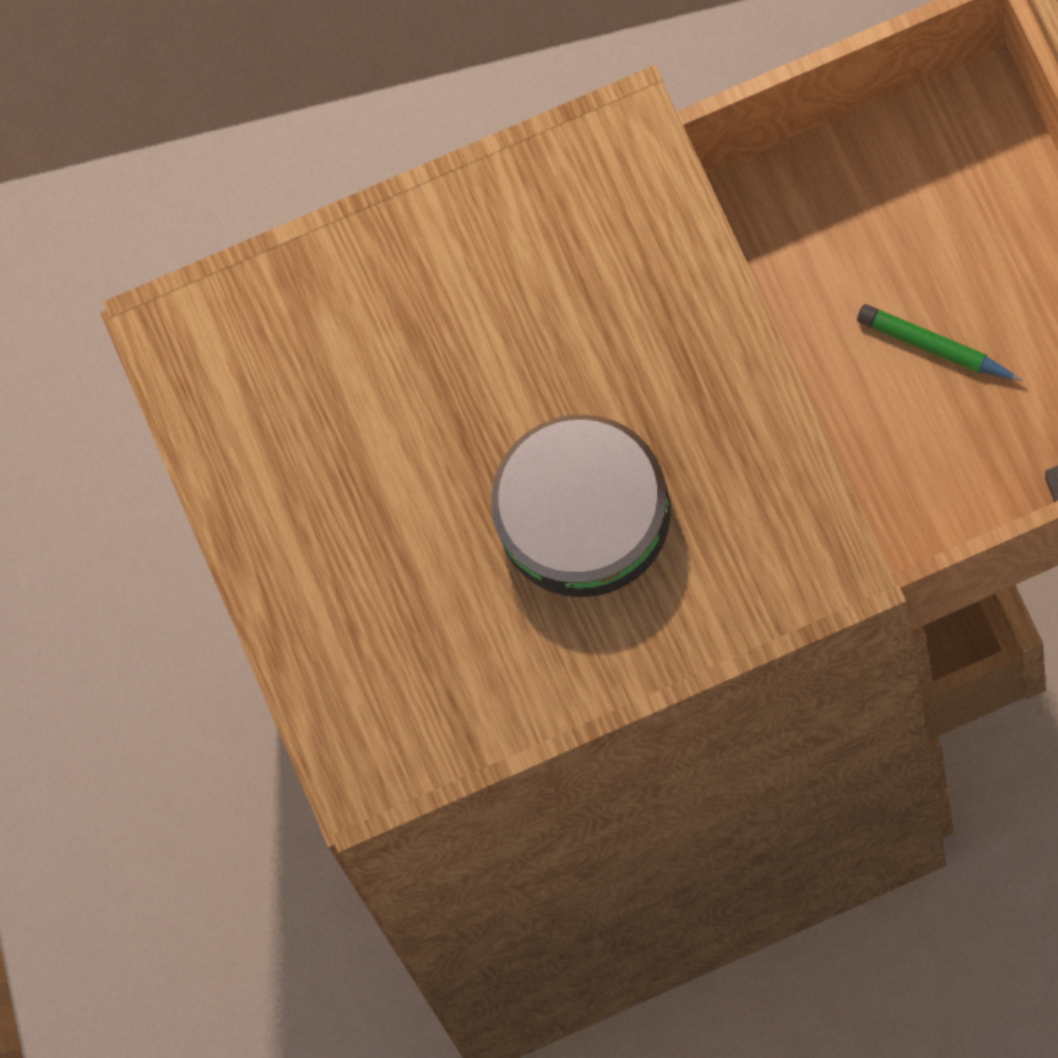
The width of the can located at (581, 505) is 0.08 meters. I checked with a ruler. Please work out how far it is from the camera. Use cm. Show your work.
Actual span ~ 8.0 cm (your figure)
Edge pixels: (500, 538), (662, 473)
Apparent span = sqrt((662 - 500)**2 + (538 - 473)**2) = 175 px
Focal length ~ 5330 px
Distance = focal length * actual span / apparent span = 5330 * 8.0 / 175 = 243.7 cm
